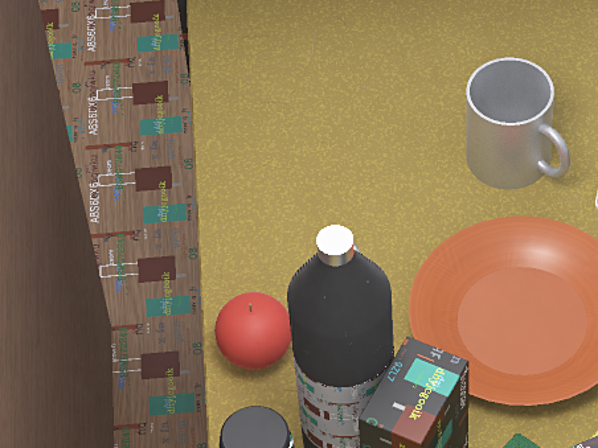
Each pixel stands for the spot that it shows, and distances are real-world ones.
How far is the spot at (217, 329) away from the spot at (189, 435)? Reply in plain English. Just about 0.77m.
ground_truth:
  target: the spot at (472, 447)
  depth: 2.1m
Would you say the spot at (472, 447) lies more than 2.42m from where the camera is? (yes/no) No.
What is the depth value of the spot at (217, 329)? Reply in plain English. That's 2.14m.
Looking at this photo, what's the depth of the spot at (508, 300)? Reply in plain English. The camera is 2.19m from the spot at (508, 300).
